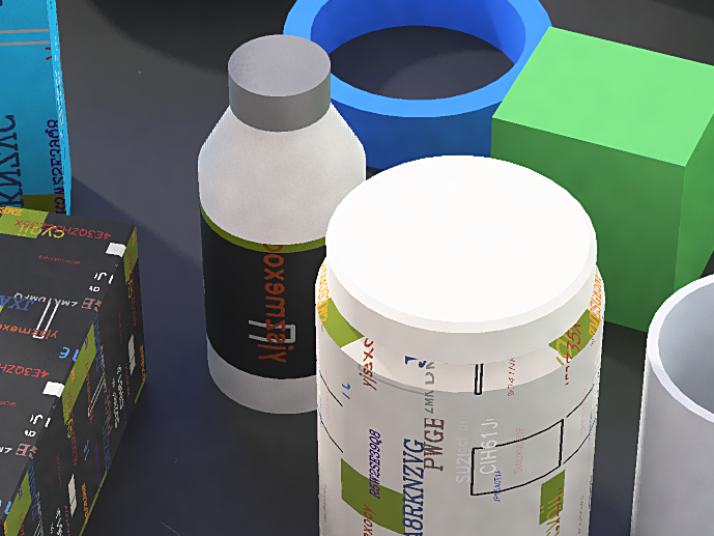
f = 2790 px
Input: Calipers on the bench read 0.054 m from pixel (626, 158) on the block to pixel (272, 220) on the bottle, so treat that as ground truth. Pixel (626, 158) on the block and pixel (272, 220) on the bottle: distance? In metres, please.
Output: 0.054 m
